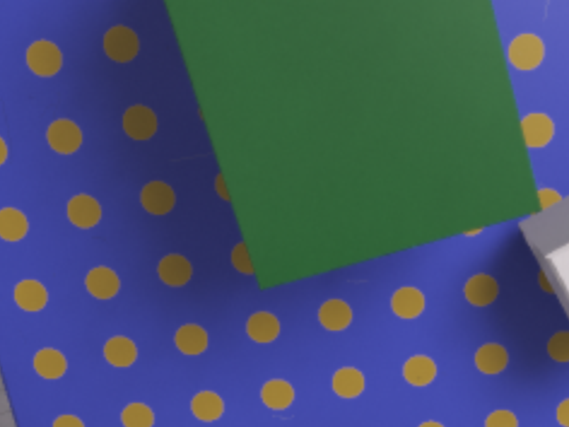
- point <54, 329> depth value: 244 millimeters
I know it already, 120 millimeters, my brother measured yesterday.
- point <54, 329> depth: 120 millimeters
